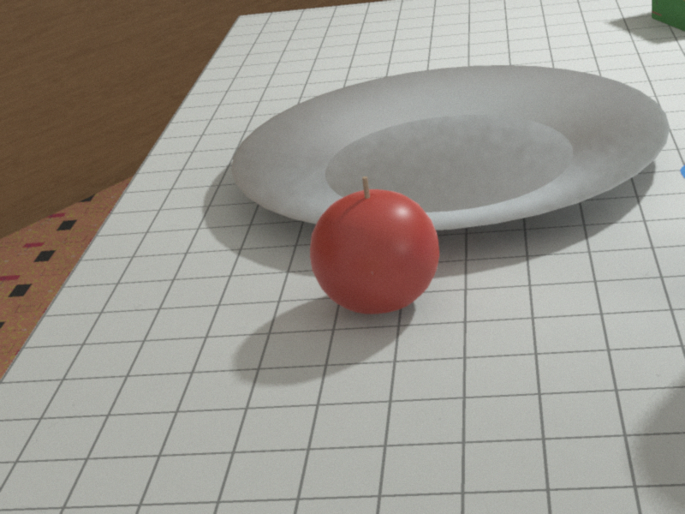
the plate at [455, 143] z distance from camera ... 28.5 inches
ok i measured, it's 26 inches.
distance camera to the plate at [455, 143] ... 26 inches
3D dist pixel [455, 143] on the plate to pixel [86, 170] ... 80.5 inches
